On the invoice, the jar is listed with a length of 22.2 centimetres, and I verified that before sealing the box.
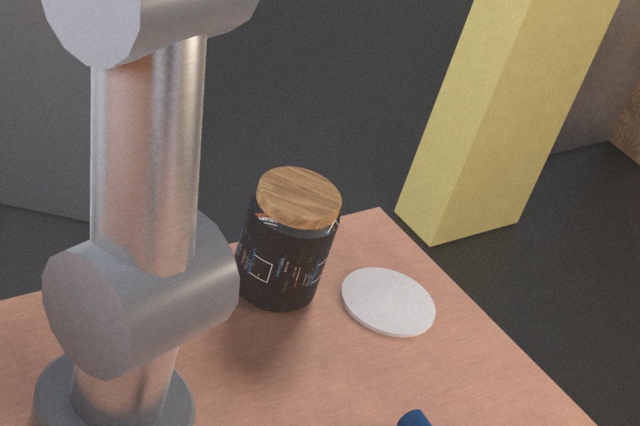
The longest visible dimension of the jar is 22.2 centimetres.
